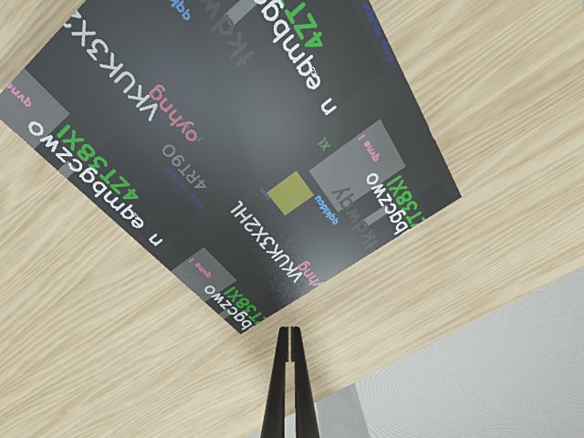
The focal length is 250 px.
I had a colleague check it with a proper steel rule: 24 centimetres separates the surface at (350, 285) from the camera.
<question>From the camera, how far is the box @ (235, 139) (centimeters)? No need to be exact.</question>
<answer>17</answer>
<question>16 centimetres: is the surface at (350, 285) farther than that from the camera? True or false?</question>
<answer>True.</answer>
